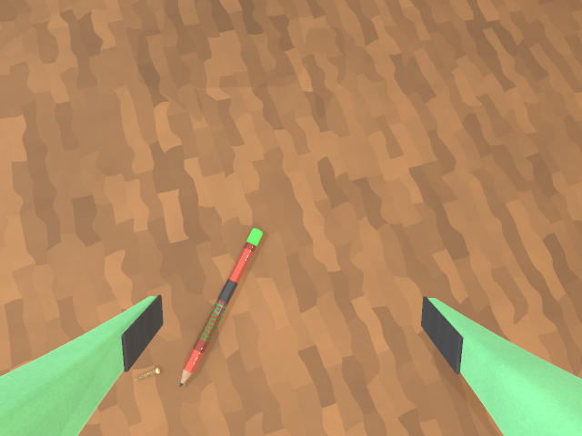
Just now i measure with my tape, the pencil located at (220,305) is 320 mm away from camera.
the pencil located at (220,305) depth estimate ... 320 mm
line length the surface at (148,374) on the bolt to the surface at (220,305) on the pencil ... 81 mm
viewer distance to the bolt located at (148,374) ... 307 mm
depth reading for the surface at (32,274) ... 326 mm
